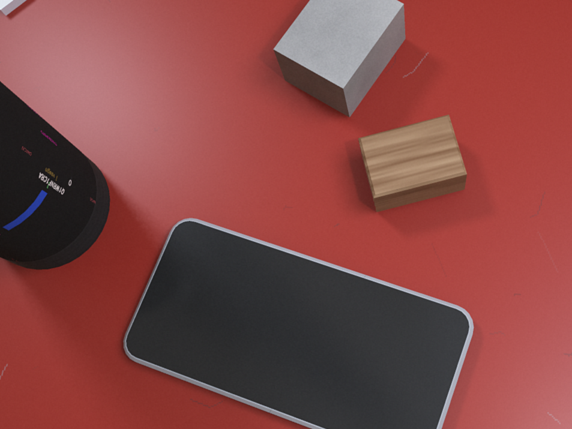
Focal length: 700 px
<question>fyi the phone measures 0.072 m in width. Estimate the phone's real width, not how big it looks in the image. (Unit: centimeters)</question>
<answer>For the phone, the width is 7.2 centimetres.</answer>
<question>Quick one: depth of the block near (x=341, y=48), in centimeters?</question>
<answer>The block near (x=341, y=48) sits 32.4 centimetres from the camera.</answer>
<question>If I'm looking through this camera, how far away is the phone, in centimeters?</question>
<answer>The distance between the lens and the phone is 31.2 centimetres.</answer>
